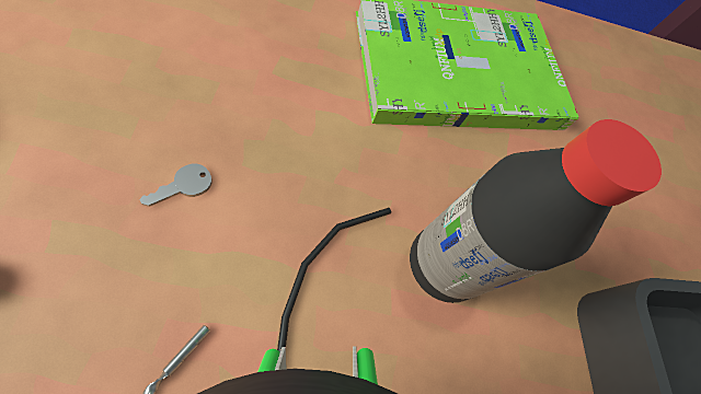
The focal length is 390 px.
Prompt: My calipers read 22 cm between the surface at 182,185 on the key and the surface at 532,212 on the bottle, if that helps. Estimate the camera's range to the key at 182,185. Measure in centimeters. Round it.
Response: 27

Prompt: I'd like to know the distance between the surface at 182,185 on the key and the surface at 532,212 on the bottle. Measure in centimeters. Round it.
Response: 22

